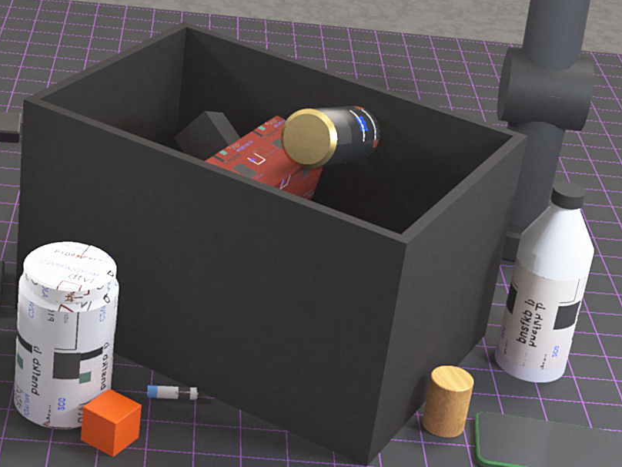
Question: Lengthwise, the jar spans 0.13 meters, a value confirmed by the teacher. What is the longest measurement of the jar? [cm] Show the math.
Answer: Real size = 13.0 cm, as given
No estimate is needed, so the answer is 13.0 cm.
